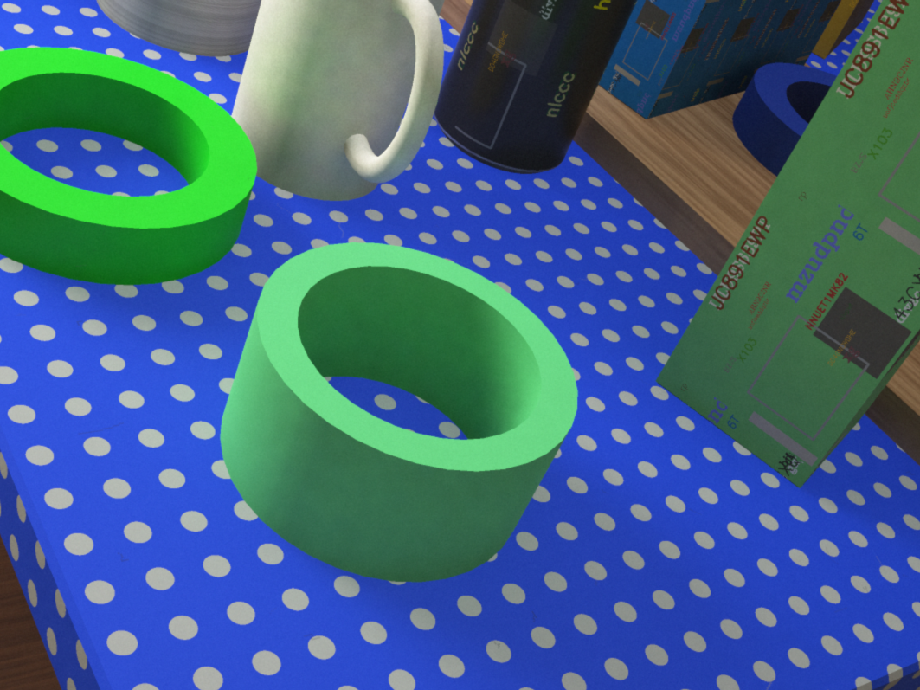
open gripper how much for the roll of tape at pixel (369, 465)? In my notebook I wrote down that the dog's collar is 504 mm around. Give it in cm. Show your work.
Depth ≈ 35.8 cm
Edge pixels: (238, 362), (549, 466)
Size in the image = √((549 - 238)² + (466 - 362)²) = 328 px
Focal length ≈ 1240 px
Actual size = depth · size in the image / focal length = 35.8 · 328 / 1240 = 9.5 cm
